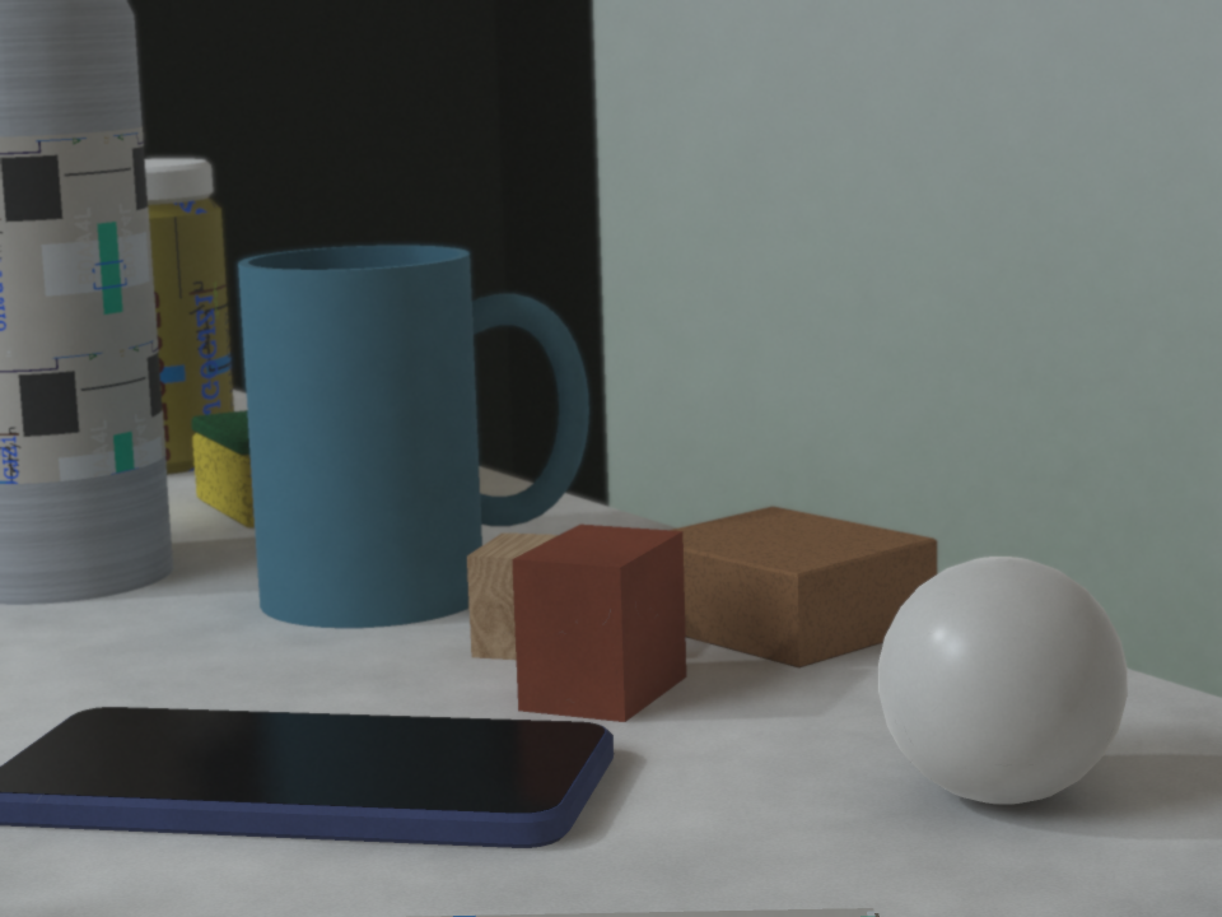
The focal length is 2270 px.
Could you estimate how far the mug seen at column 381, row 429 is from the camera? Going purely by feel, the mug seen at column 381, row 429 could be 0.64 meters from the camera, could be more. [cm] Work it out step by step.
True size ≈ 10.7 cm
Edges: (249, 444), (587, 422)
Size in the image = sqrt((587 - 249)^2 + (444 - 422)^2) = 339 px
Distance from the camera = focal length * true size / size in the image = 2270 * 10.7 / 339 = 71.6 cm
